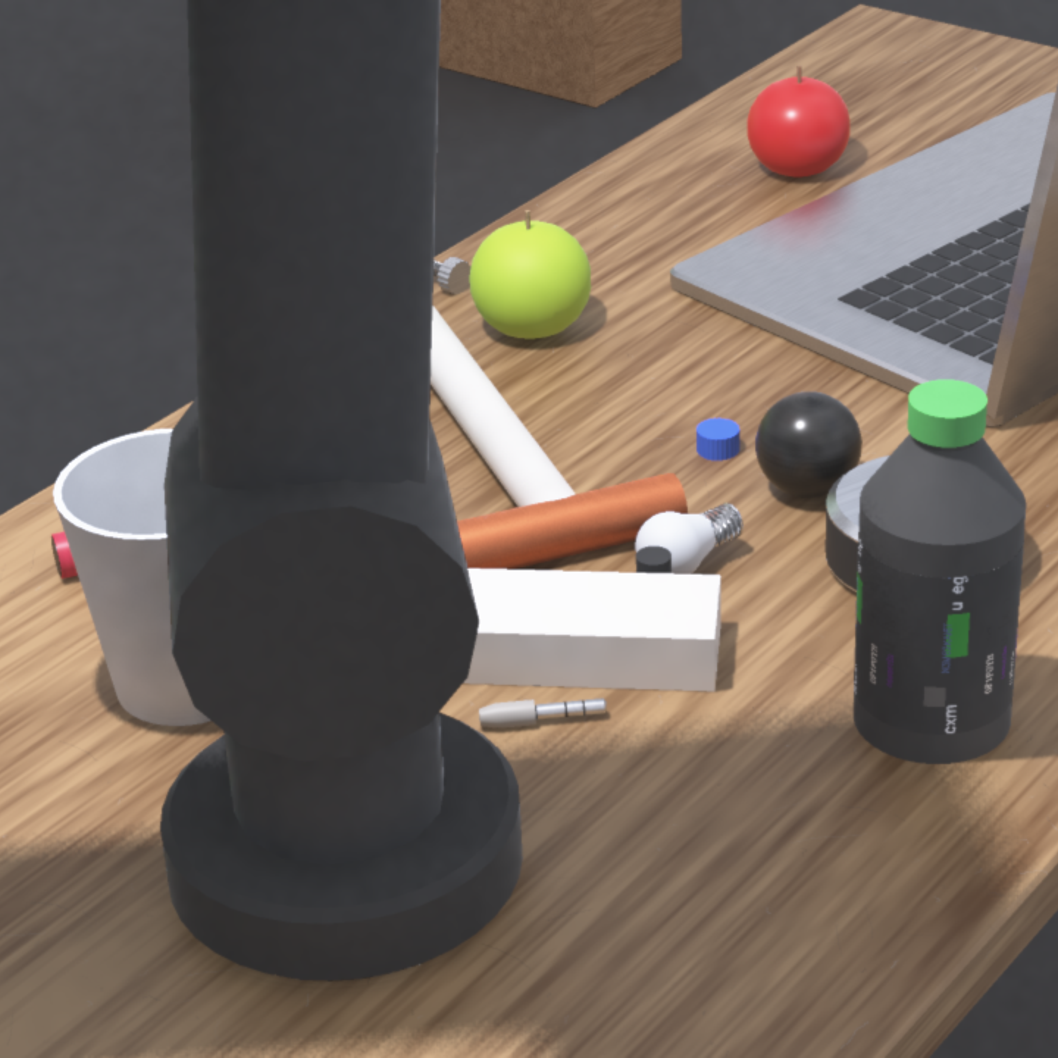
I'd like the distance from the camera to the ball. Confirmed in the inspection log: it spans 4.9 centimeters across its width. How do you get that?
Real span ≈ 4.9 cm (as stated)
Edges: (768, 479), (845, 406)
Apparent span = sqrt((845 - 768)^2 + (479 - 406)^2) = 106 px
Focal length ≈ 2630 px
Depth = focal length * real span / apparent span = 2630 * 4.9 / 106 = 121.6 cm
